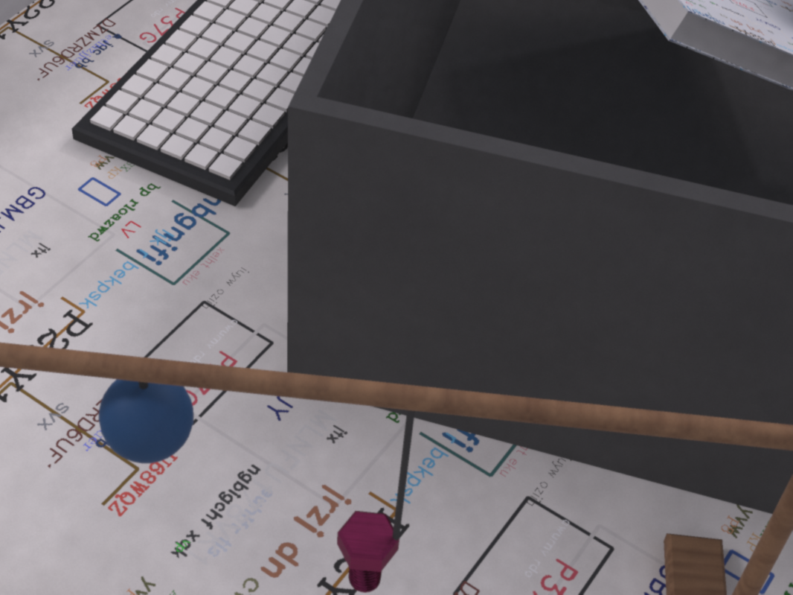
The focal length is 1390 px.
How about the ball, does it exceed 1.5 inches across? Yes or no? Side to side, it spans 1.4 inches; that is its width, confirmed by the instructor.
No

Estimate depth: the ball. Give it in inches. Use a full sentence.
Measured from the camera, the ball is 20.6 inches away.

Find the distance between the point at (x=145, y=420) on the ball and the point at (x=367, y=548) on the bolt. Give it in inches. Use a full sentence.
The distance from the point at (x=145, y=420) on the ball to the point at (x=367, y=548) on the bolt is 4.8 inches.

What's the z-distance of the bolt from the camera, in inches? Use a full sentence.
The bolt is at a depth of 23 inches.

